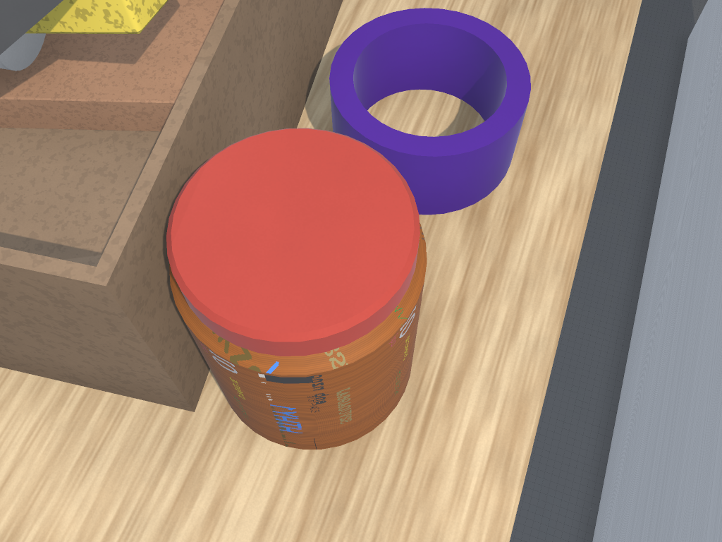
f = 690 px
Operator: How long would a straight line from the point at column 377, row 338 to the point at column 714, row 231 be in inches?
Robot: 34.4 in
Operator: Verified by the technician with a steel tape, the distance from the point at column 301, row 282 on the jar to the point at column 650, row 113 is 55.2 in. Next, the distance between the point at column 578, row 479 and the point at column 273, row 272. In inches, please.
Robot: 38.8 in
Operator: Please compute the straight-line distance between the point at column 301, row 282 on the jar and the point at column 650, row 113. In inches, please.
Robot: 55.2 in
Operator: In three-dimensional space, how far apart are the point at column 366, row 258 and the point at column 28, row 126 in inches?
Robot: 9.9 in
